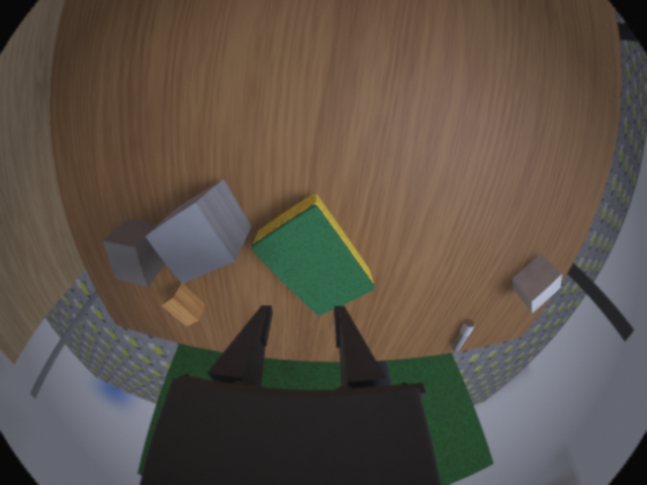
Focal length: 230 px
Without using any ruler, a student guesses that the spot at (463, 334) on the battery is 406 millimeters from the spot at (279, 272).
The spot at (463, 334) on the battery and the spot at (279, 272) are 302 millimeters apart.
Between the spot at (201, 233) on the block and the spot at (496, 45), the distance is 307 millimeters.
